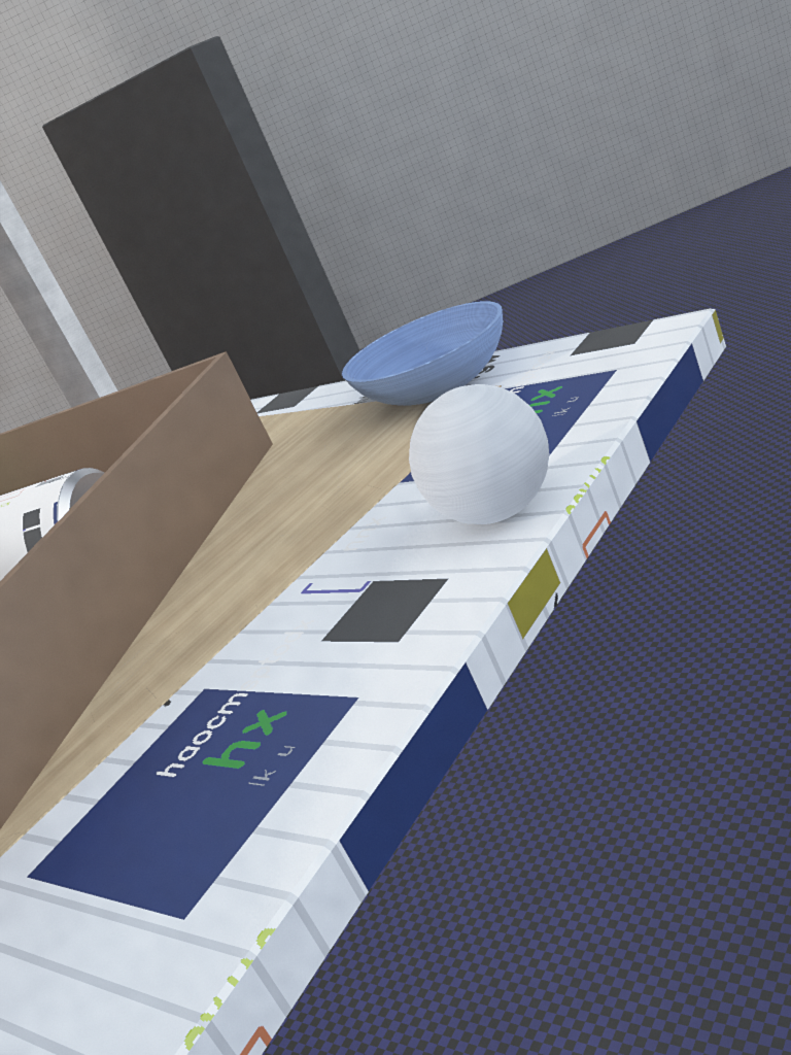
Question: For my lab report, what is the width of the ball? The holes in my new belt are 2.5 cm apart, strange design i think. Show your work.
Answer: Depth ≈ 48.7 cm
Opposite edges: (409, 454), (548, 454)
Apparent span = 548 − 409 = 139 px
Focal length ≈ 1050 px
Actual span = depth × apparent span / focal length = 48.7 × 139 / 1050 = 6.4 cm
